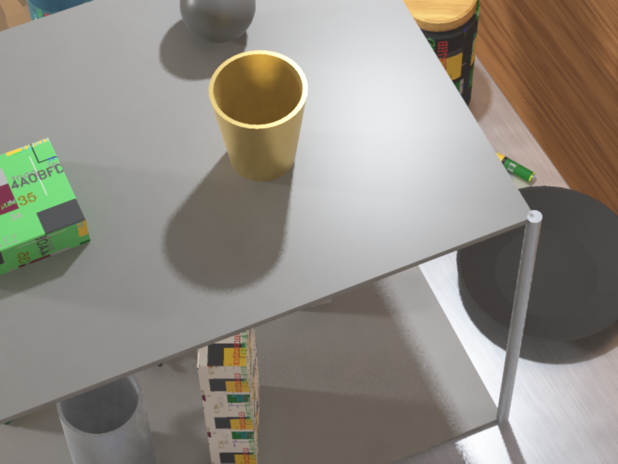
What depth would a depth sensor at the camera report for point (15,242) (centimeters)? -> roughly 117.7cm
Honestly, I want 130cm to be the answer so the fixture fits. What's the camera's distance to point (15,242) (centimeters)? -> roughly 117.7cm
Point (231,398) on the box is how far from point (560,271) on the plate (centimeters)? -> roughly 37cm
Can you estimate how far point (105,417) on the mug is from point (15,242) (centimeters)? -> roughly 31.1cm
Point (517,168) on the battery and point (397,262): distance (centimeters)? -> roughly 43.7cm
